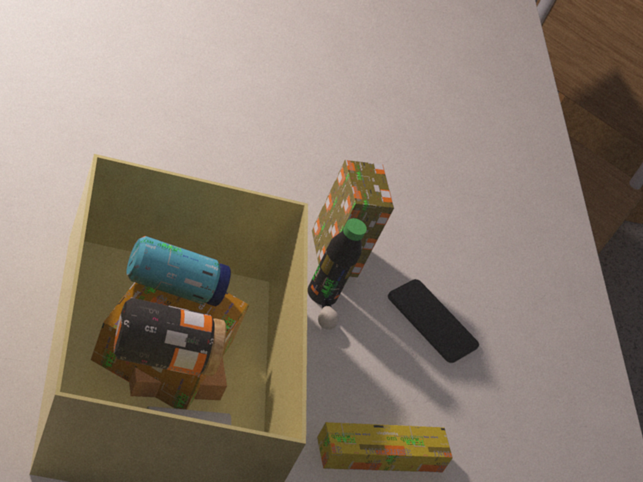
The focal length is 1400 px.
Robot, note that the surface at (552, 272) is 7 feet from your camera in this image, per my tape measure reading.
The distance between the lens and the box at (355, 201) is 6.1 feet.
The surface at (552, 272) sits 7 feet from the camera.
